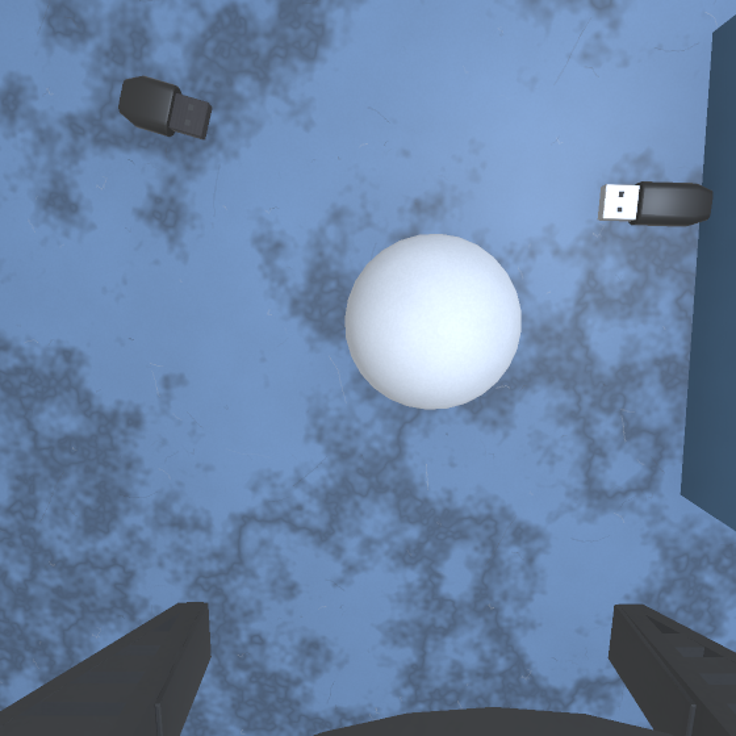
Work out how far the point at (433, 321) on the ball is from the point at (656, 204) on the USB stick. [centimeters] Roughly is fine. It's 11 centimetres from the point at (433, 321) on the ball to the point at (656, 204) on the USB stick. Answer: 11 centimetres
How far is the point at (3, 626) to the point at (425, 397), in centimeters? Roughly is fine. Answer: 23 centimetres
